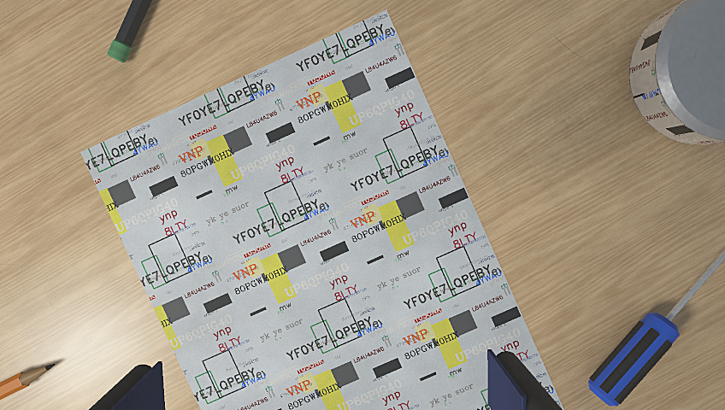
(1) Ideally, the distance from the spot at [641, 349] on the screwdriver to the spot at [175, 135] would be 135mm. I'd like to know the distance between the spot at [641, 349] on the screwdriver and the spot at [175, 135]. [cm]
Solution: 30.6 centimetres
